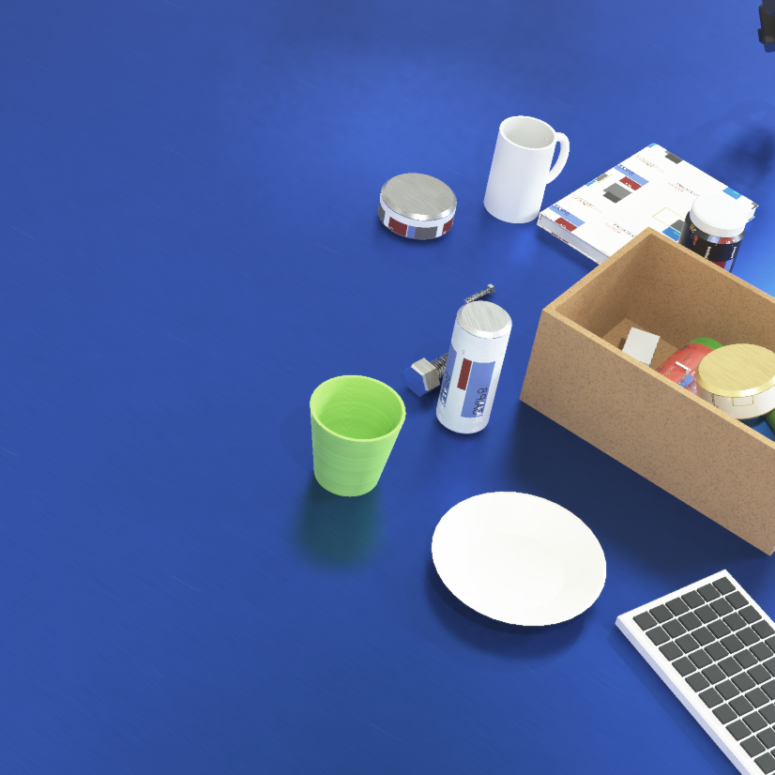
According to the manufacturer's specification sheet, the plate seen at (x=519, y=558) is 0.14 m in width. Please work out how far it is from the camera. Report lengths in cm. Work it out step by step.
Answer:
Physical span = 14.0 cm (given)
Edges: (433, 534), (603, 582)
Span in pixels = √((603 - 433)² + (582 - 534)²) = 177 px
Focal length ≈ 1750 px
Depth = focal length × physical span / span in pixels = 1750 × 14.0 / 177 = 138.4 cm
